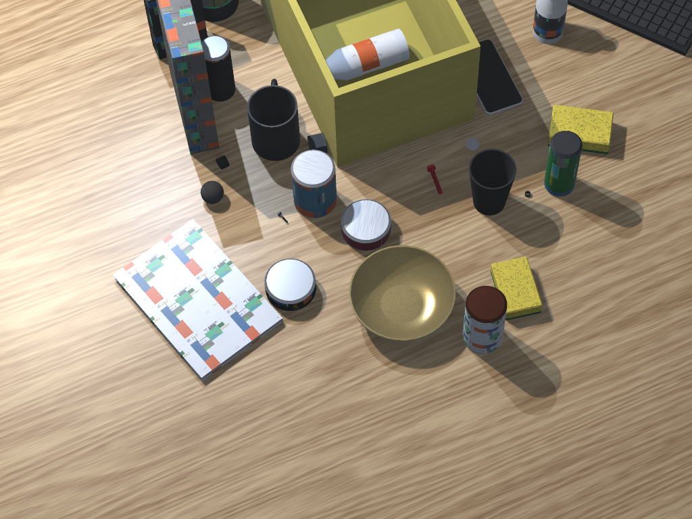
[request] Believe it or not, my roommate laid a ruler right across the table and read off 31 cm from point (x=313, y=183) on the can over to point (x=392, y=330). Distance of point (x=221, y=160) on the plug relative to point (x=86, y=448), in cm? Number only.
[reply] 64
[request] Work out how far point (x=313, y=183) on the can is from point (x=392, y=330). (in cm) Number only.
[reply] 31
